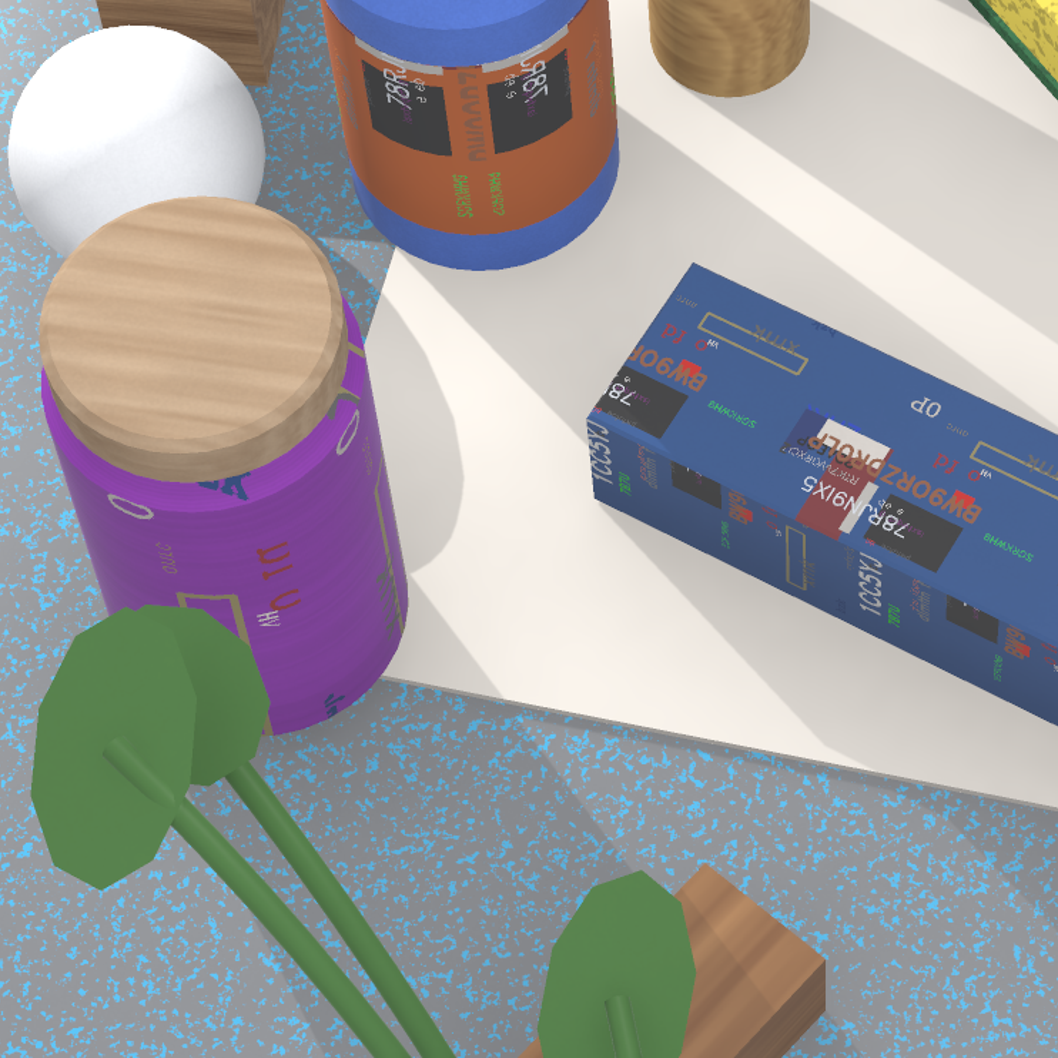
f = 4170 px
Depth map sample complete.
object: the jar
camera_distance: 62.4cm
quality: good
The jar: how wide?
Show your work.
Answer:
Depth = 62.4 cm, as given
Endpoints: (74, 504), (379, 428)
Size in the image = sqrt((379 - 74)**2 + (504 - 428)**2) = 314 px
Real size = depth * size in the image / focal length = 62.4 * 314 / 4170 = 4.7 cm
